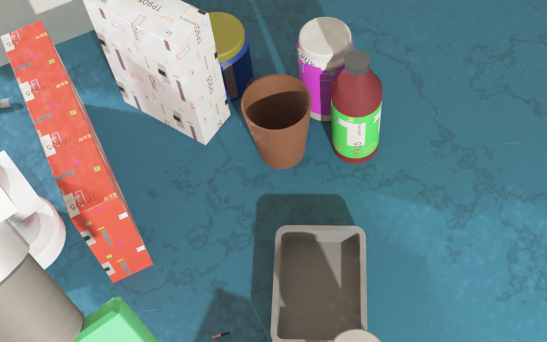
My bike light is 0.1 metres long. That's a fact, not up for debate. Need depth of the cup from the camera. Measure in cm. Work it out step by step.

Real span ≈ 12.8 cm
Edge pixels: (267, 164), (280, 74)
Apparent span = √((280 - 267)² + (164 - 74)²) = 91 px
Focal length ≈ 750 px
Depth = focal length × real span / apparent span = 750 × 12.8 / 91 = 105.5 cm
